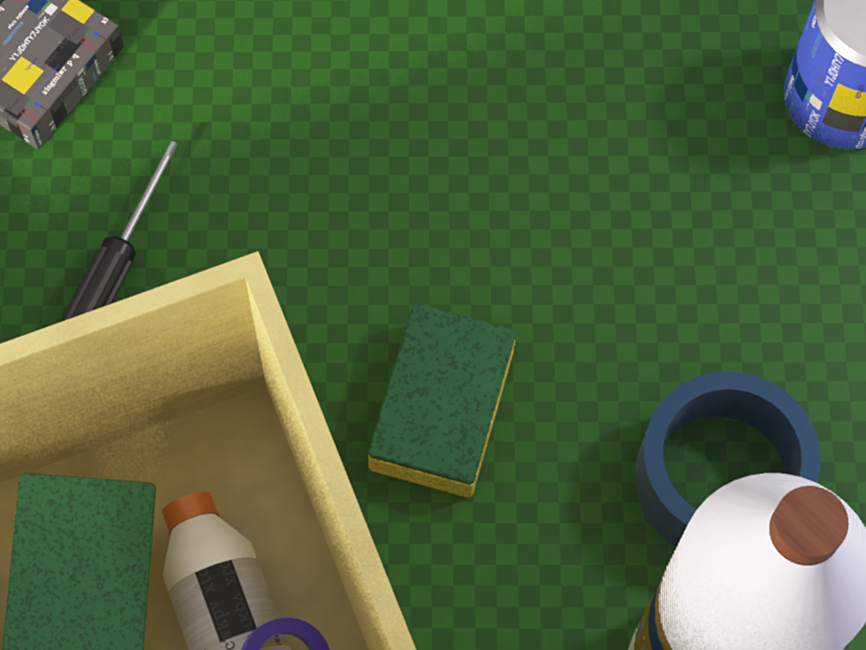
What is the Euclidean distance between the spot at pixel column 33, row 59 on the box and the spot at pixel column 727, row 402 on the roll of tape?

18.3 in

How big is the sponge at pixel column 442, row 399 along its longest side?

3.9 in

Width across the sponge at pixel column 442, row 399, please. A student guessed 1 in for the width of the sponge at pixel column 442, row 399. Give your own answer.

2.5 in

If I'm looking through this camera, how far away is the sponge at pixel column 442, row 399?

45.1 in

